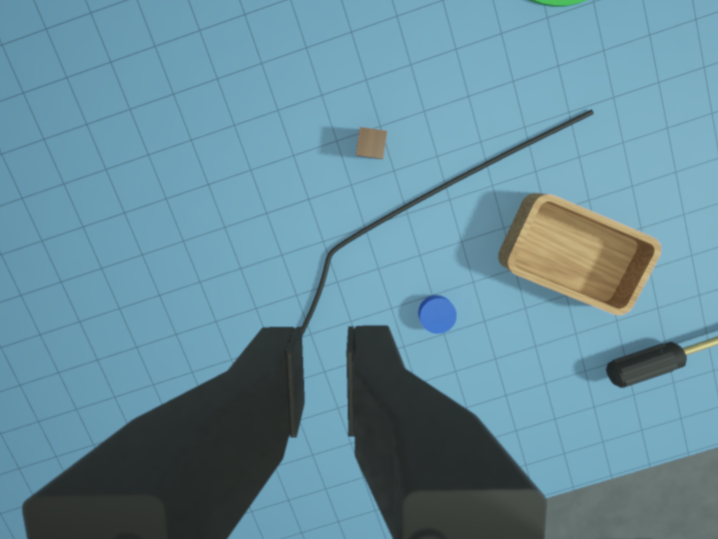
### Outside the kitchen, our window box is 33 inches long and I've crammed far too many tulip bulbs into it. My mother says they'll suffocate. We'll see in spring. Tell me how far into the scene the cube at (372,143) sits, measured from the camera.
~13.1 inches

